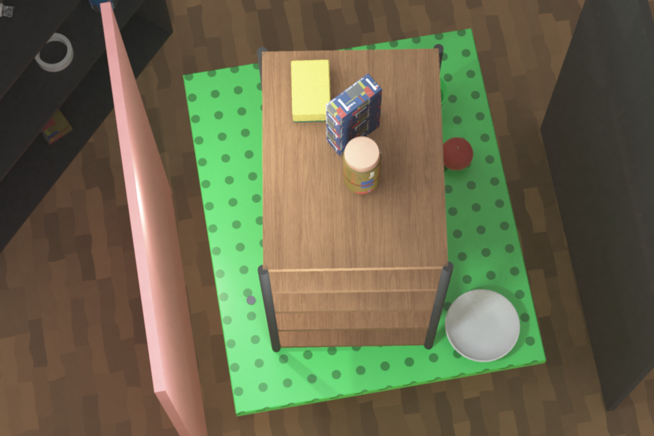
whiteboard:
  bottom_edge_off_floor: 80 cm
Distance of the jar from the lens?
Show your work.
True size ≈ 6.3 cm
Endpoints: (343, 165), (380, 165)
Size in pixels = 380 − 343 = 37 px
Focal length ≈ 1490 px
Depth = focal length × true size / size in pixels = 1490 × 6.3 / 37 = 253.7 cm
